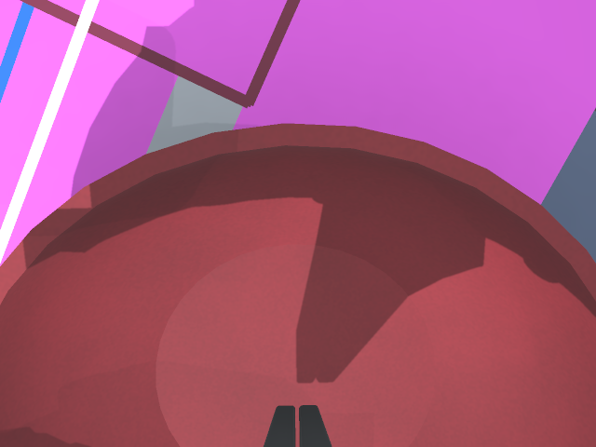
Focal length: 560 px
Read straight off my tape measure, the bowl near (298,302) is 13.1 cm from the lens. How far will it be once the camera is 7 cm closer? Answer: 6.1 cm
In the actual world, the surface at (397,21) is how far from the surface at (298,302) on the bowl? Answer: 6.6 cm
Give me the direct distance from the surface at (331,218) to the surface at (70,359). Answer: 6.3 cm
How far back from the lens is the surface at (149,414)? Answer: 13.4 cm
